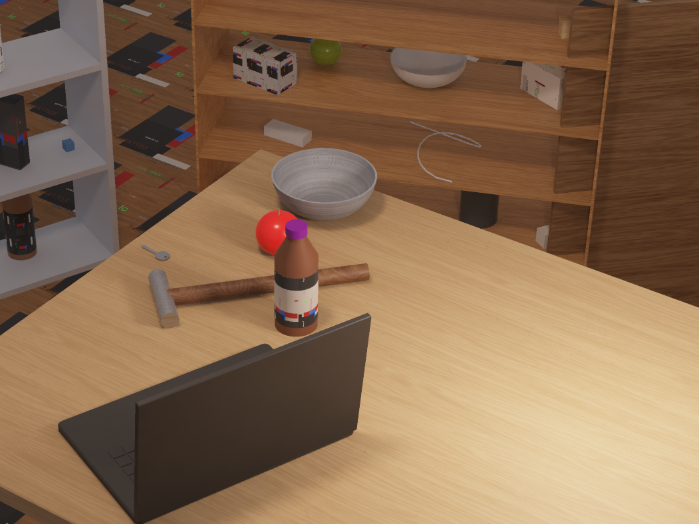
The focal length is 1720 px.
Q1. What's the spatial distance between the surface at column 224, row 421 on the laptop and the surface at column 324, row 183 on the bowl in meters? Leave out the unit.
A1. 0.74

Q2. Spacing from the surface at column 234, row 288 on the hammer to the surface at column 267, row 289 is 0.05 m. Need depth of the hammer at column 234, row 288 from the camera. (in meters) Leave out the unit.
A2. 2.59

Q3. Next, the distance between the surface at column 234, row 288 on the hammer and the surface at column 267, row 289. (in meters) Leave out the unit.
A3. 0.05

